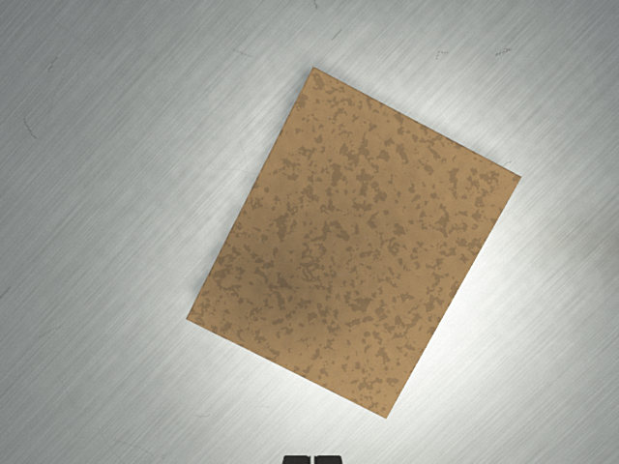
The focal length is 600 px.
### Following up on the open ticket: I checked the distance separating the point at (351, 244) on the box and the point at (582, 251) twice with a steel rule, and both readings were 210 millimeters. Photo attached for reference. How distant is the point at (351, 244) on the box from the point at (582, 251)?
210 millimeters.

